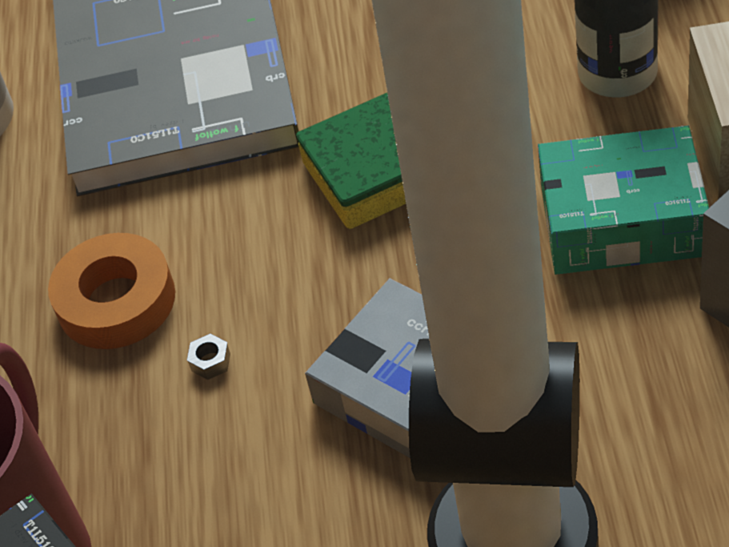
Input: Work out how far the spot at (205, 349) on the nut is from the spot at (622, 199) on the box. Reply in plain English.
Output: Straight-line distance, the spot at (205, 349) on the nut to the spot at (622, 199) on the box: 23.1 cm.
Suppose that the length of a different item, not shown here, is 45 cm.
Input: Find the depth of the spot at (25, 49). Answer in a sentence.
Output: Seen from the camera, the spot at (25, 49) lies at a depth of 103 cm.
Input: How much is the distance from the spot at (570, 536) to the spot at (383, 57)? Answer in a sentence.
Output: As the crow flies, the spot at (570, 536) to the spot at (383, 57) is 30 cm.
